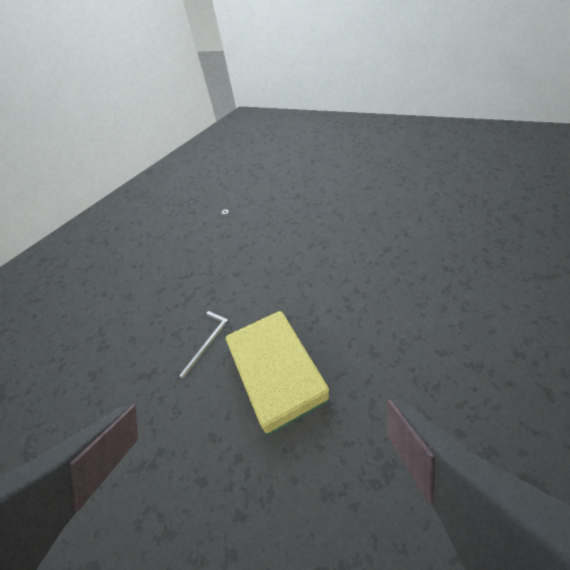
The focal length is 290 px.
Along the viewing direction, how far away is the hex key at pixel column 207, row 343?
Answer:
12.4 inches
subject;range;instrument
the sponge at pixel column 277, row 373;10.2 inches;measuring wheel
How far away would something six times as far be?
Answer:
61.2 inches
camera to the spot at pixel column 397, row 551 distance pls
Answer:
7.7 inches
